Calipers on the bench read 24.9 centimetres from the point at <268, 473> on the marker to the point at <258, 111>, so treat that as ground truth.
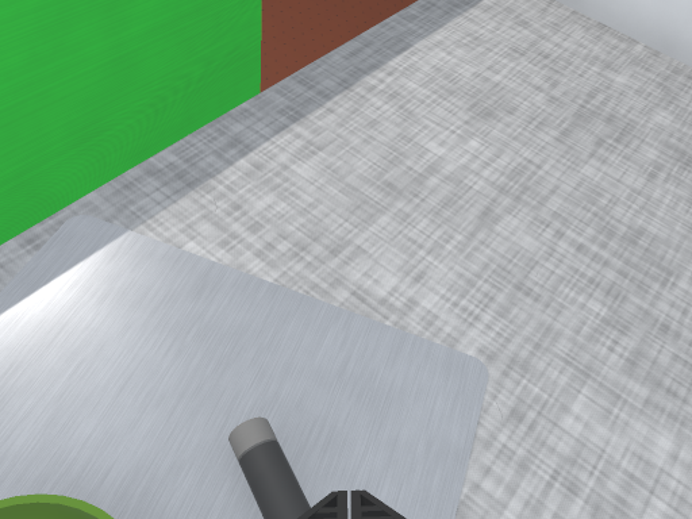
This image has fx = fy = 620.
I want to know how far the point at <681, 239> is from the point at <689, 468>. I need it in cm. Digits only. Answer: 15.7
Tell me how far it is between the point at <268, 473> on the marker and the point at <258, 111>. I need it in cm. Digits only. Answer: 24.9
